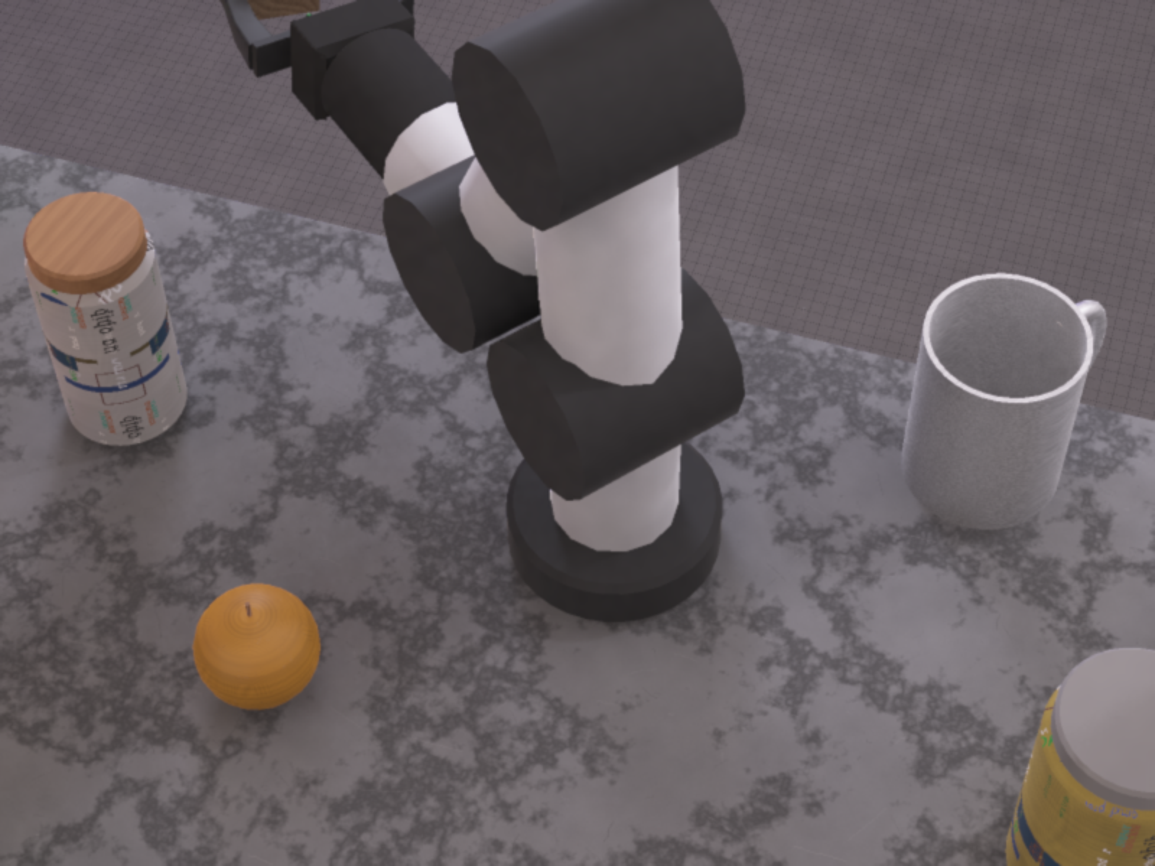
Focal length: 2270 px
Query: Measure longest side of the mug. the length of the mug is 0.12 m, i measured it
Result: 0.12 m
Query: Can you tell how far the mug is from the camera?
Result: approx. 1.01 m
